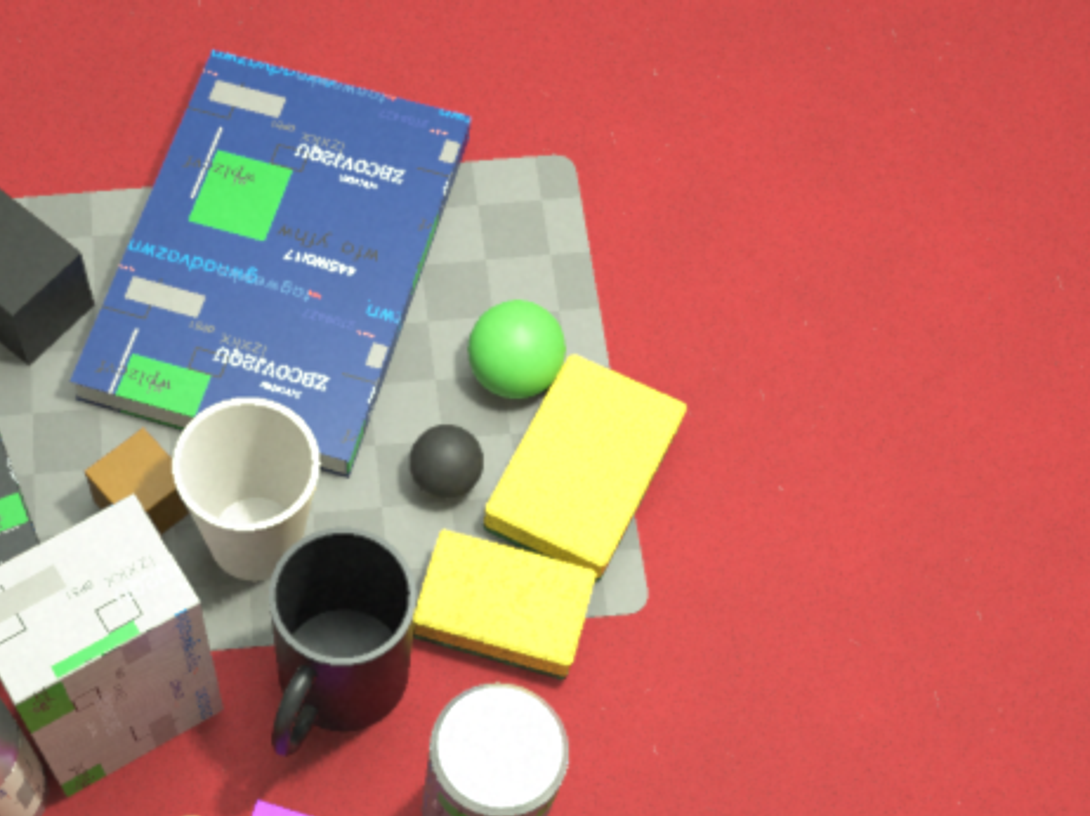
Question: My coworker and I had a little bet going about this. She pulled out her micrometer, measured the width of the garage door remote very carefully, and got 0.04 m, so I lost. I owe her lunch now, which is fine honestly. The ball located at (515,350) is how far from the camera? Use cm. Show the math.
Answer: Physical span ≈ 5.5 cm
Edge pixels: (468, 349), (565, 349)
Apparent span = 565 - 468 = 97 px
Focal length ≈ 1760 px
Distance from the camera = focal length × physical span / apparent span = 1760 × 5.5 / 97 = 99.8 cm
